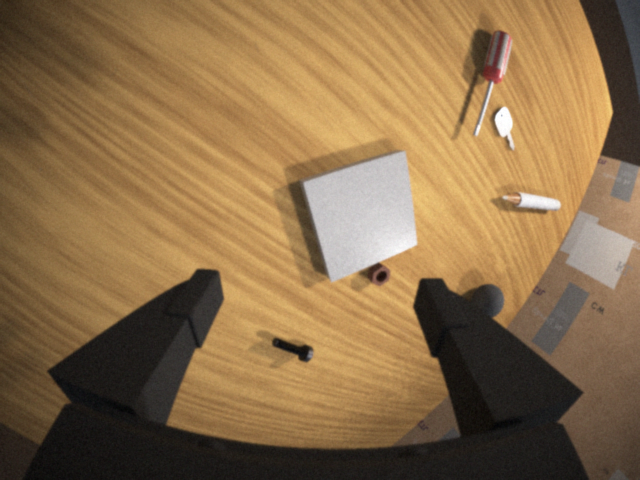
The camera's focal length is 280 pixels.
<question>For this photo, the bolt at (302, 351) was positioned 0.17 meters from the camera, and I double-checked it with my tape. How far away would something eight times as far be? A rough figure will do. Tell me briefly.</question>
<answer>Going by the figure you gave, it's 1.36 meters.</answer>
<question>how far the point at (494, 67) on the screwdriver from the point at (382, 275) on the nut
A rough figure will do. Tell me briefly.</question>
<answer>Straight line: 0.16 meters.</answer>
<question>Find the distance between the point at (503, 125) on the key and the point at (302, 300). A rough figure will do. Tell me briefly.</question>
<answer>I get 0.19 meters.</answer>
